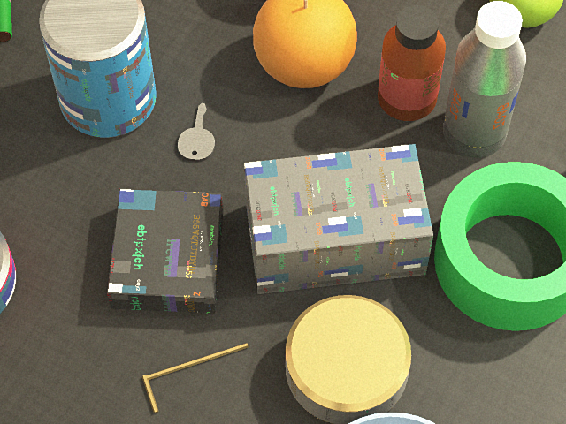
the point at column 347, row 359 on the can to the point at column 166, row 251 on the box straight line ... 151 millimetres
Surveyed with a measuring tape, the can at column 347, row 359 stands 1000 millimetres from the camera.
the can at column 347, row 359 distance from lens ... 1000 millimetres
